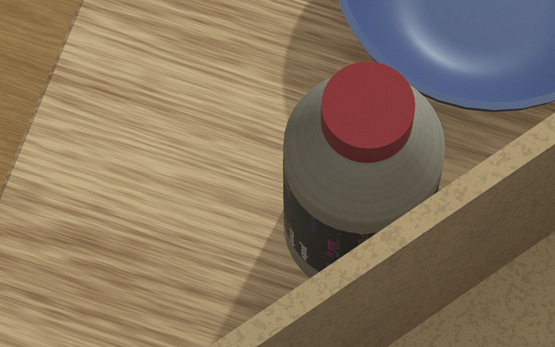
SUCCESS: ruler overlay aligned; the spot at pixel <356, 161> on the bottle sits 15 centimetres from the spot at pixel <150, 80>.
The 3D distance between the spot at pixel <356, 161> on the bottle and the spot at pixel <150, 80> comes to 15 centimetres.
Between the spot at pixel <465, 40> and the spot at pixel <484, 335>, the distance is 11.8 centimetres.
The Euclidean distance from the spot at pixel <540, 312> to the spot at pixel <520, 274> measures 1.6 centimetres.
